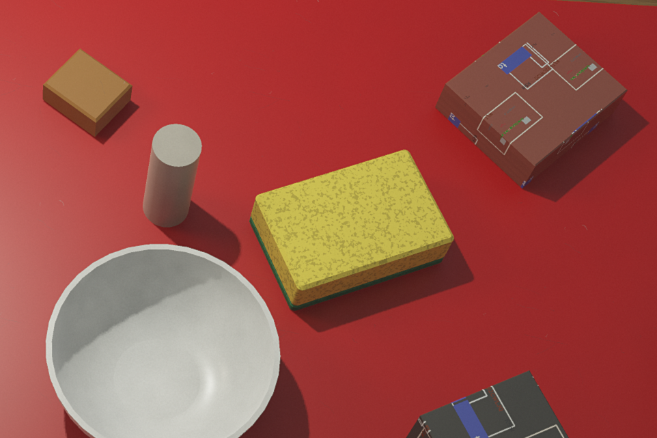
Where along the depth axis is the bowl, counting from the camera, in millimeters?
851mm
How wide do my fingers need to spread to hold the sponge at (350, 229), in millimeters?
68mm
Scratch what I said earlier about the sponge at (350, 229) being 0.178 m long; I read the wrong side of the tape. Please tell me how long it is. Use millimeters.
101mm
